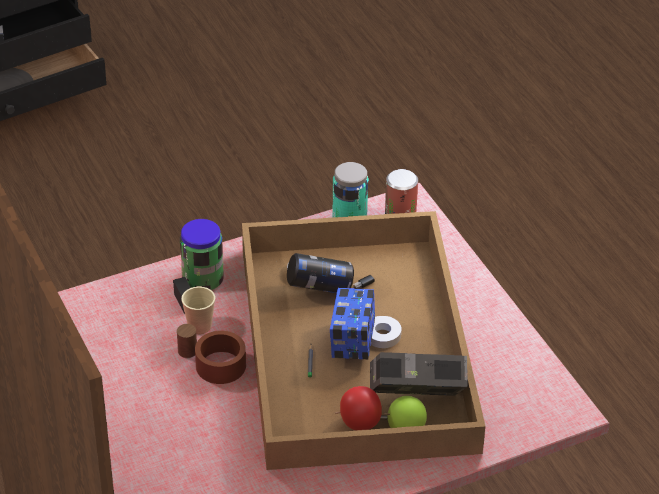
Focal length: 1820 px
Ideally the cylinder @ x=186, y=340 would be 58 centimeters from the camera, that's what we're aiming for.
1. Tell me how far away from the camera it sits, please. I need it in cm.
349
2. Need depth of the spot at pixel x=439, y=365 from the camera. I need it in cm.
336
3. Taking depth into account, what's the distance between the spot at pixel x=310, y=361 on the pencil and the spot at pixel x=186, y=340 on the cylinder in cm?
24
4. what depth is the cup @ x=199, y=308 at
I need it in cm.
359
